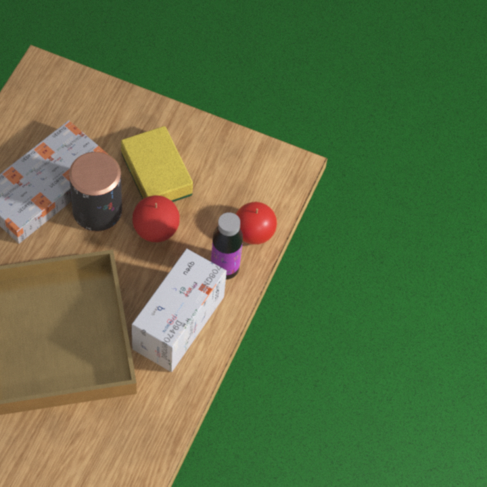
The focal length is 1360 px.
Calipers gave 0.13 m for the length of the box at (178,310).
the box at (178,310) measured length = 0.13 m
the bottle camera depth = 1.54 m
